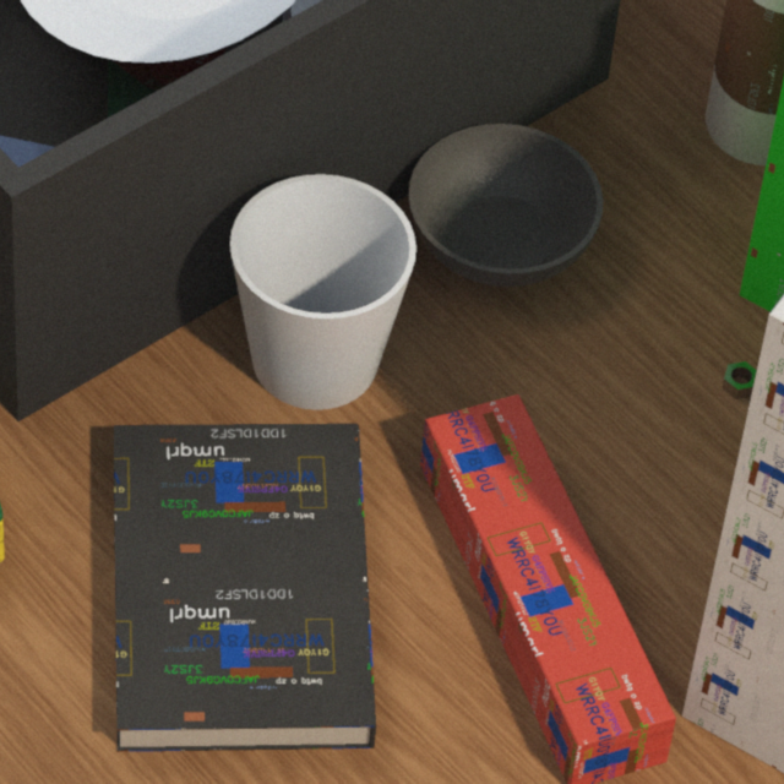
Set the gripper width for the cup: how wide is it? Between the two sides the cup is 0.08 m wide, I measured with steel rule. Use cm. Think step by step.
Physical size = 8.0 cm (from the question)
No estimate is needed, so the answer is 8.0 cm.
